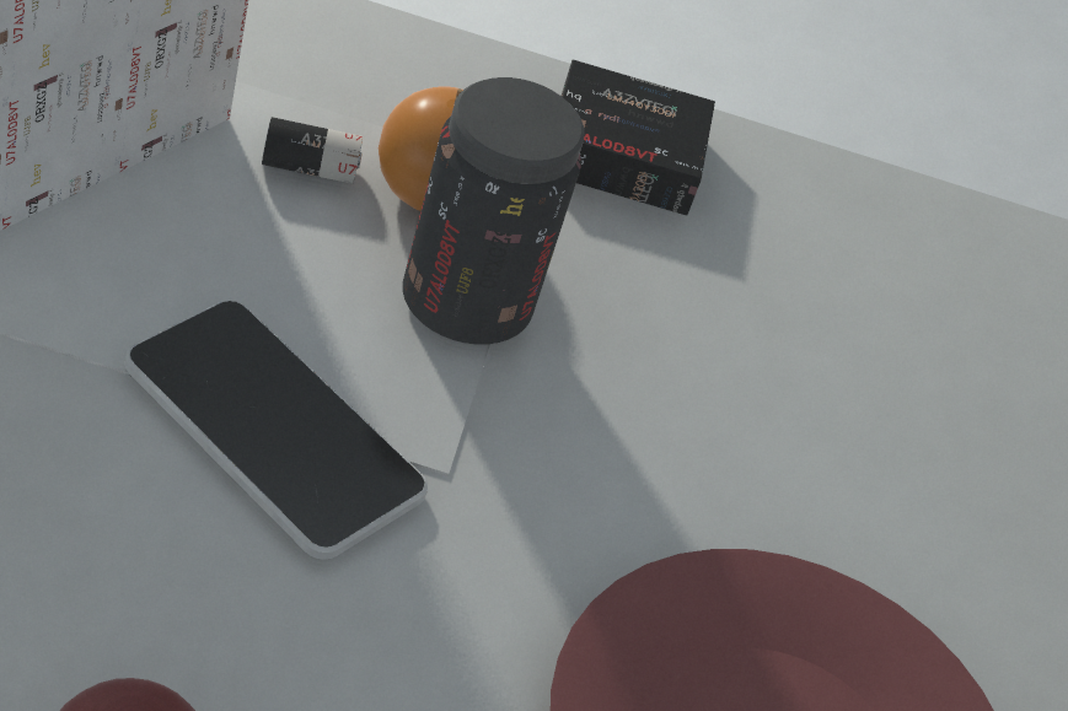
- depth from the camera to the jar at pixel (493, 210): 932 millimeters
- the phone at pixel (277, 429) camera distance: 926 millimeters
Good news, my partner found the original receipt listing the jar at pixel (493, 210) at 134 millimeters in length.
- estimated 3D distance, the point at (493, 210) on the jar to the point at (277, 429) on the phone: 143 millimeters
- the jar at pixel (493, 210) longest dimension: 134 millimeters
